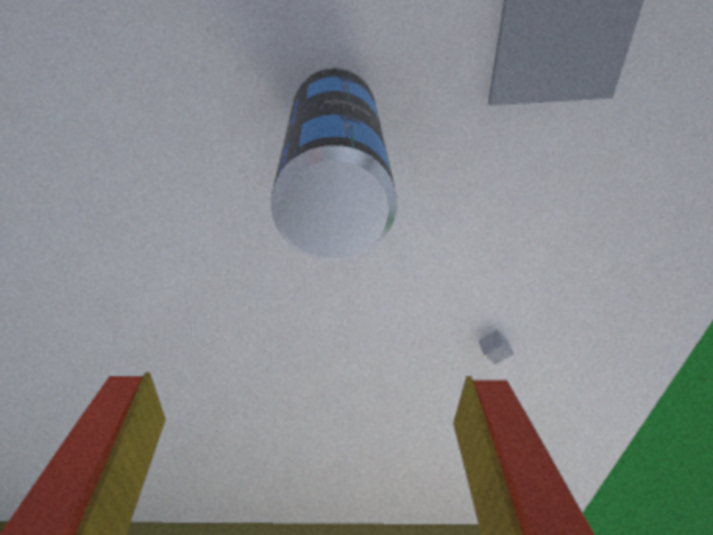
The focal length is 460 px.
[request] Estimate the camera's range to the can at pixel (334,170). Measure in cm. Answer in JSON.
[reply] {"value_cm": 18.1}
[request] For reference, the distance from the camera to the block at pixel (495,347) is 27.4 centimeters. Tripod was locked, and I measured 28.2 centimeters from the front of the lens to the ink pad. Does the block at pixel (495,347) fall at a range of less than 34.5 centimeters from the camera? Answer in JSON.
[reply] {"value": true}
